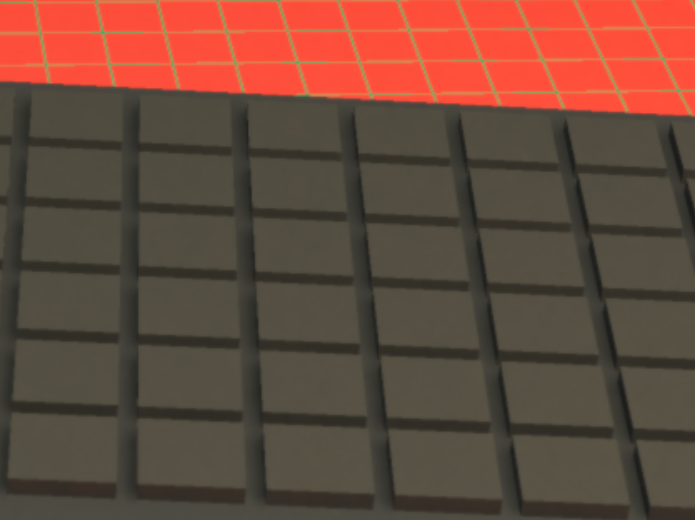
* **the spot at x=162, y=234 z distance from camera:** 0.491 m
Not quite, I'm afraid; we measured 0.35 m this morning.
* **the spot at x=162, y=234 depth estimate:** 0.35 m
